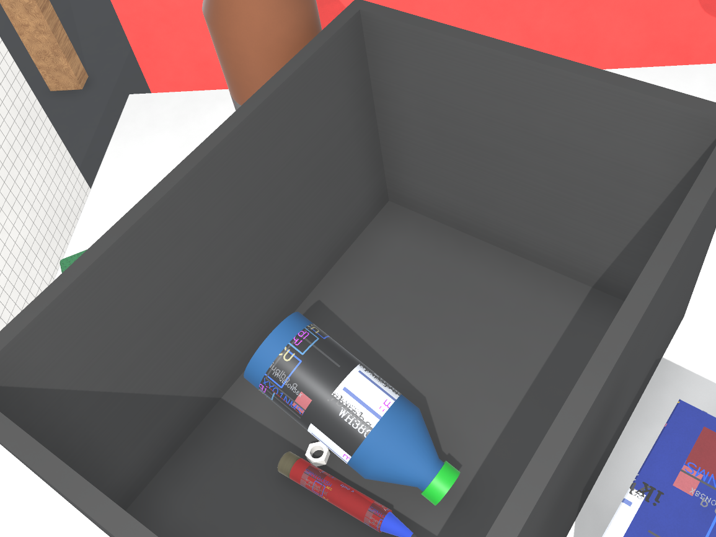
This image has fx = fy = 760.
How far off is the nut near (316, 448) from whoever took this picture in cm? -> That's 59.7 cm.
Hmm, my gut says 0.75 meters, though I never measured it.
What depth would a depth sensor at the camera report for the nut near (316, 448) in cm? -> Maybe 59.7 cm.
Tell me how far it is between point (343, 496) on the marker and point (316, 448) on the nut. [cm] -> I'd say 5.3 cm.
